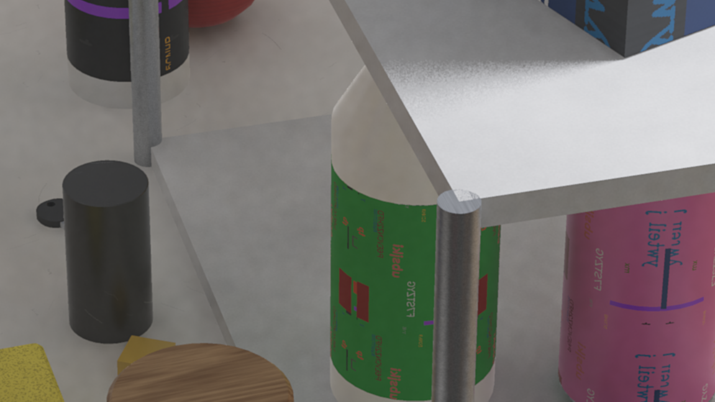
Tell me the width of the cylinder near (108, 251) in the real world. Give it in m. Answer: 0.035
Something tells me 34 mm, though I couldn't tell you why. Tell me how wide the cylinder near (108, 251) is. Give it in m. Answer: 0.035
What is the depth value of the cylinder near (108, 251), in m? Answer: 1.27
